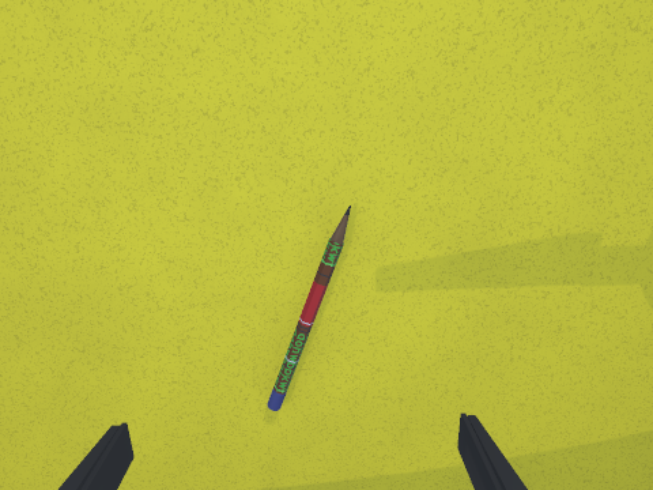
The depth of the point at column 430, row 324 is 24.1cm.
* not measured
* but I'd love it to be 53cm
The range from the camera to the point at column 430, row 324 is 24.1cm.
